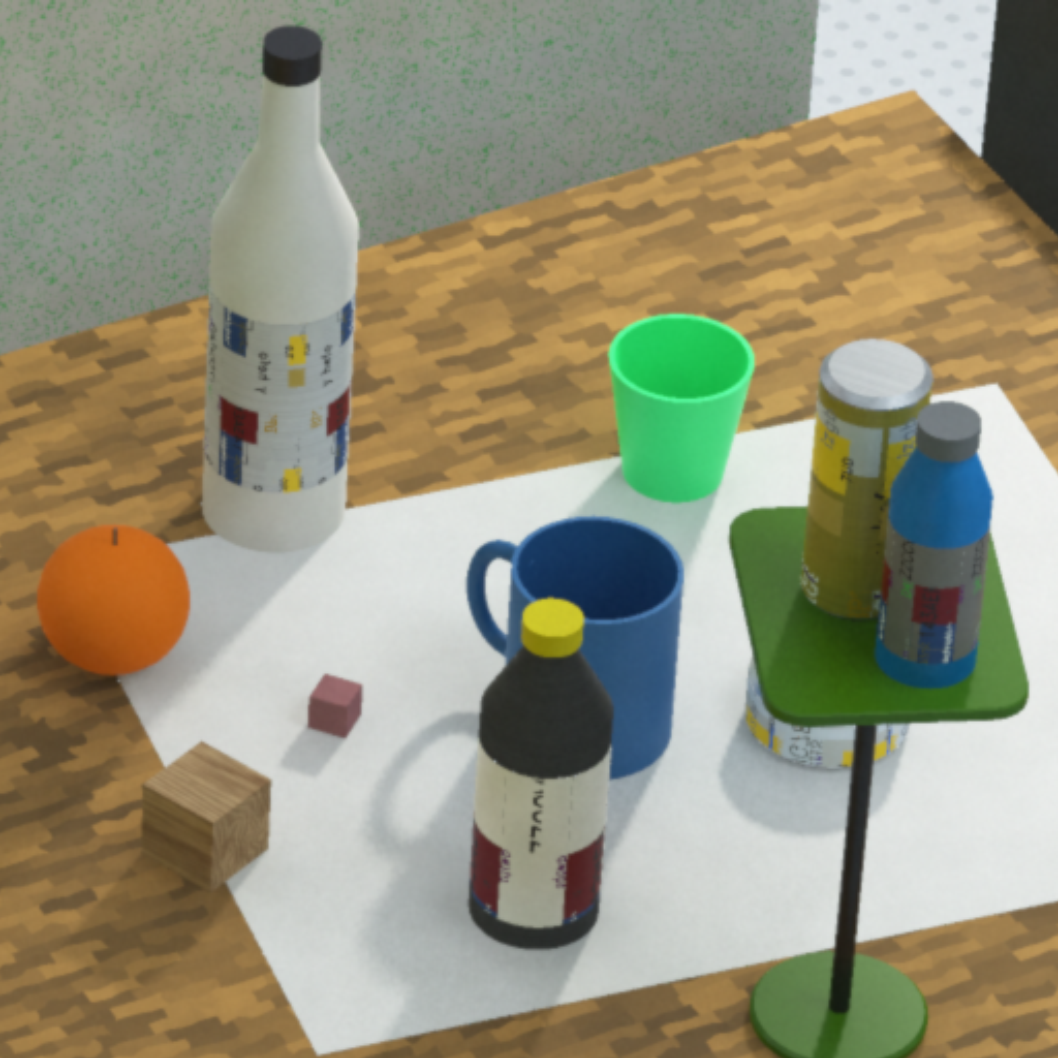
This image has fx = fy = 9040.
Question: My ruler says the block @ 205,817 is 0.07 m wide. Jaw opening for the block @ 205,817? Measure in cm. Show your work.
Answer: Physical span = 7.0 cm, as given
No estimate is needed, so the answer is 7.0 cm.
